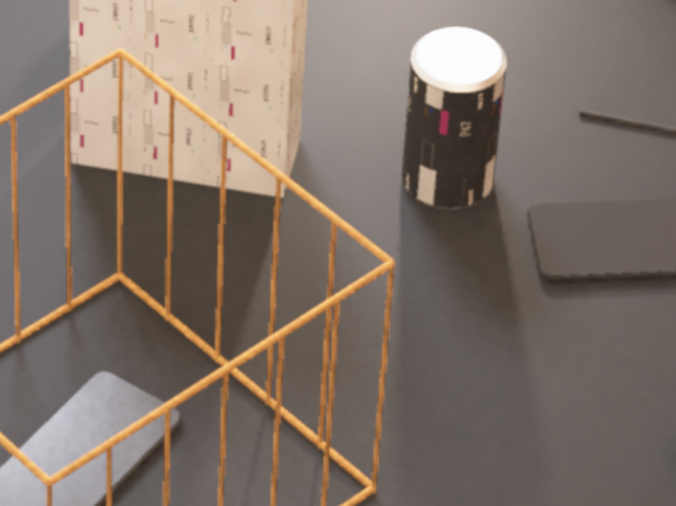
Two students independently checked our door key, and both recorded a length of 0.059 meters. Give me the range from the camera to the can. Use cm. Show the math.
Actual size ~ 13.2 cm
Opposite edges: (446, 208), (461, 28)
Size in pixels = sqrt((461 - 446)**2 + (208 - 28)**2) = 181 px
Focal length ~ 3510 px
Depth = focal length * actual size / size in pixels = 3510 * 13.2 / 181 = 256.0 cm
